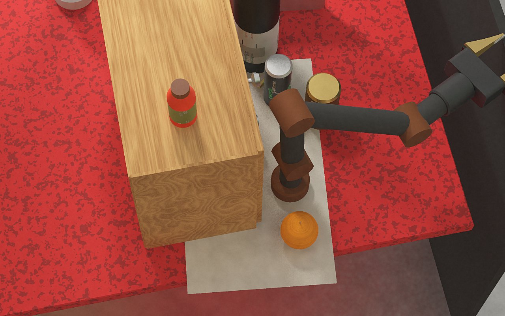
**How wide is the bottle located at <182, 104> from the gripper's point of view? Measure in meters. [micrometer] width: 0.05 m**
0.05 m

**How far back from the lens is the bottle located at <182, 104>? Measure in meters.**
2.01 m

